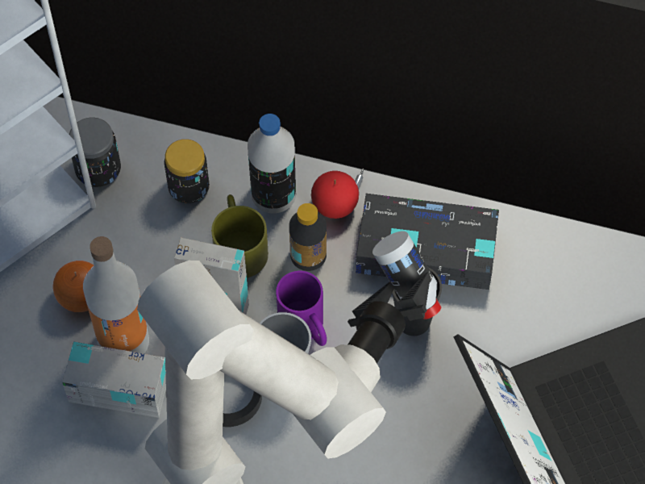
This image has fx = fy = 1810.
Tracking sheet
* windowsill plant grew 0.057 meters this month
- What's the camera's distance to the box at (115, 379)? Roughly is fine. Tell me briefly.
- I'd estimate 2.6 meters.
